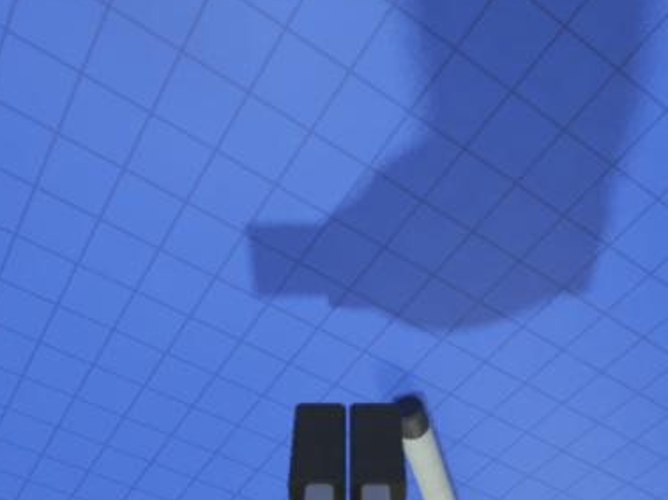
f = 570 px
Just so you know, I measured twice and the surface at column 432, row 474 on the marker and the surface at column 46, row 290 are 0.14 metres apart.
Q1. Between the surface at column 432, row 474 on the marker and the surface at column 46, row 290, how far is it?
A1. Based on your figure, 0.14 metres.

